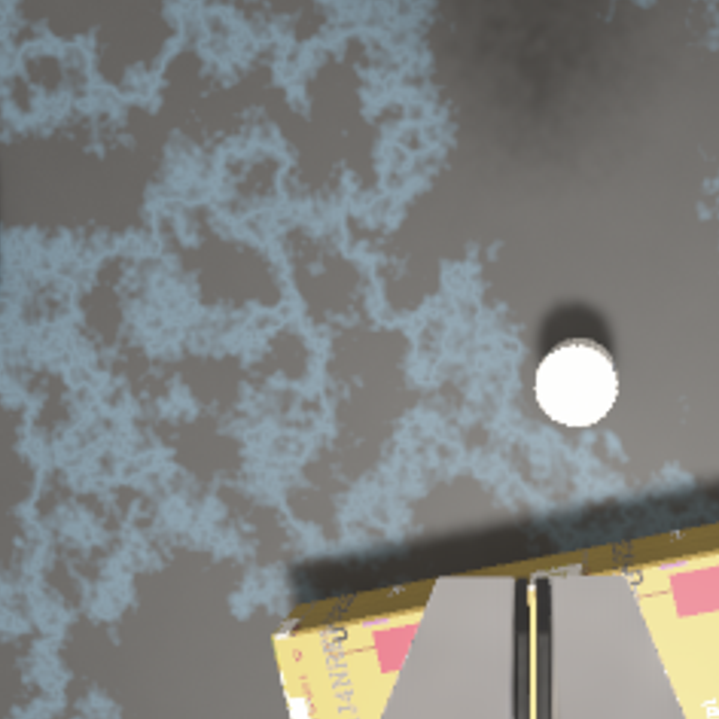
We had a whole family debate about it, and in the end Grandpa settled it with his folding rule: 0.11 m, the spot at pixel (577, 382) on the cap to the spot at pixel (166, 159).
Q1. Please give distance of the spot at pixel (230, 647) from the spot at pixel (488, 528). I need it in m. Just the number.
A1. 0.07

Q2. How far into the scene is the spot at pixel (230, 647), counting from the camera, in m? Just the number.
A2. 0.3

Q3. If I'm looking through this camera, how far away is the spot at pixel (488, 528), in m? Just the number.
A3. 0.28

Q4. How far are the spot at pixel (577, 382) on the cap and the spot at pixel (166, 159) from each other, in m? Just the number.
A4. 0.11

